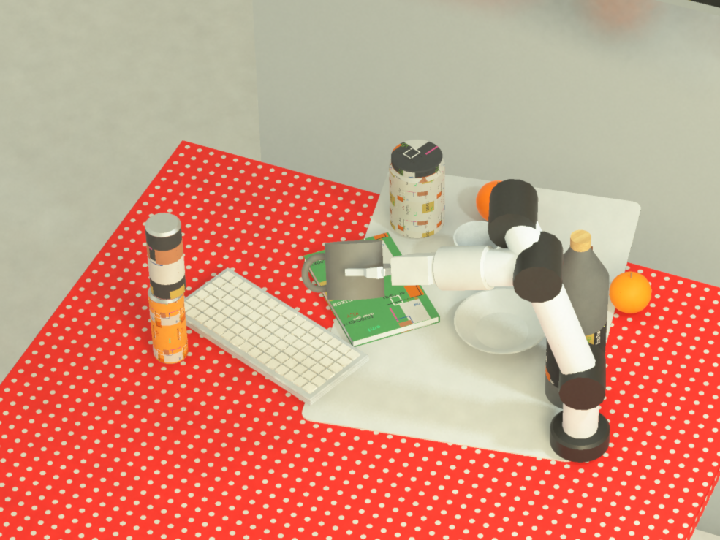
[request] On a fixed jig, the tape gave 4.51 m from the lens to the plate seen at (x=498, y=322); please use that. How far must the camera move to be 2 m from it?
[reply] 2.51 m
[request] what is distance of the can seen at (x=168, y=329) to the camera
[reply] 4.41 m
